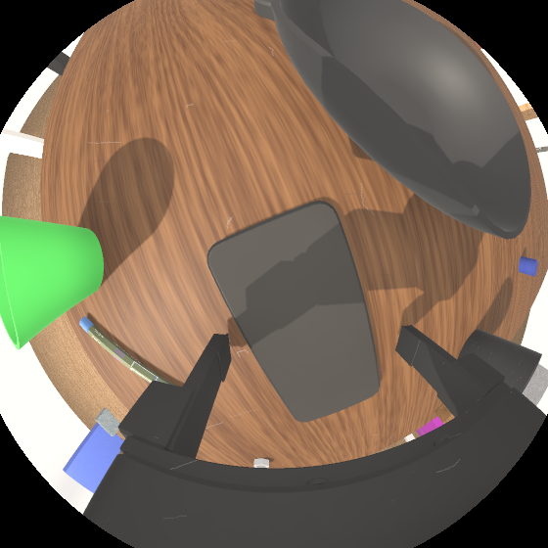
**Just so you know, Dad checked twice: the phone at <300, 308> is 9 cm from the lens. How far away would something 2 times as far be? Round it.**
18 cm

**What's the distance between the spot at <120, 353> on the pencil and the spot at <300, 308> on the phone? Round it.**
Roughly 13 cm

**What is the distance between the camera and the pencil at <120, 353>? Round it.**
Roughly 10 cm

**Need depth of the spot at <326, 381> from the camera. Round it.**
Roughly 10 cm

